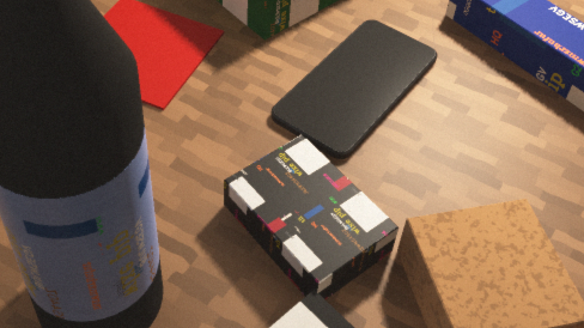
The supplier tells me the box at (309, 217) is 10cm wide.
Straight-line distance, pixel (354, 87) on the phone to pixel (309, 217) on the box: 14.8cm.
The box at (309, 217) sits 48.9cm from the camera.
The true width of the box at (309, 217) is 10cm.
